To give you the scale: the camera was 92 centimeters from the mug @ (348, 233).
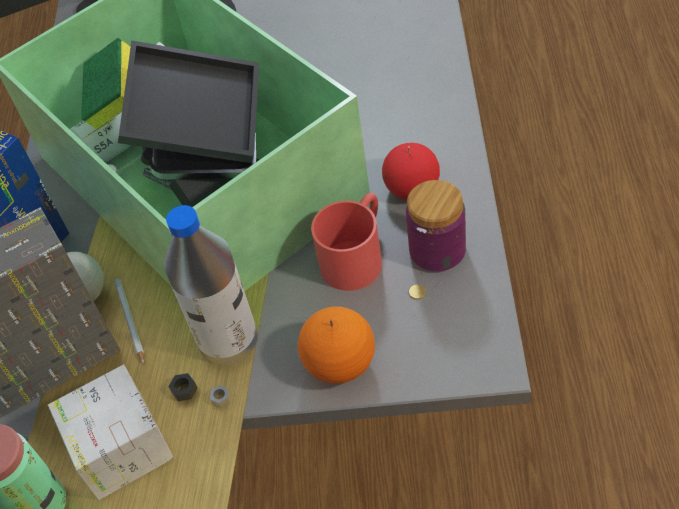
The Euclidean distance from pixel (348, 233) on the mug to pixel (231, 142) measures 14 centimeters.
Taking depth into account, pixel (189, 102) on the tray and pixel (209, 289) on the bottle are 21 centimeters apart.
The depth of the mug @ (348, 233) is 92 centimeters.
